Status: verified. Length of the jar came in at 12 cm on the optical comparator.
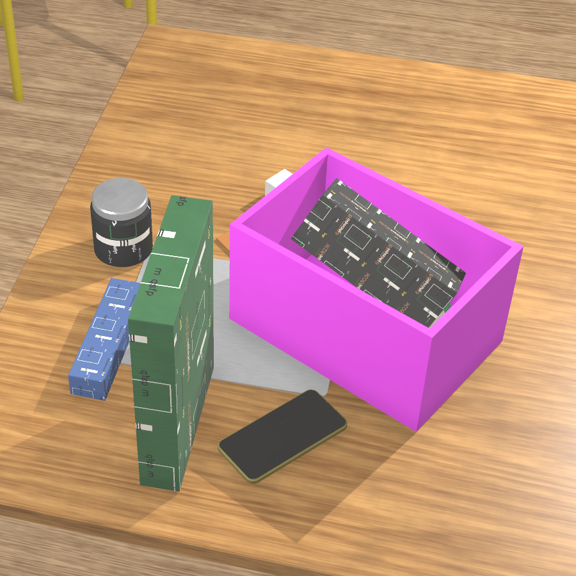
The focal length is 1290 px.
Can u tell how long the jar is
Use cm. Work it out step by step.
Physical size = 12.0 cm (from the question)
Answer: 12.0 cm
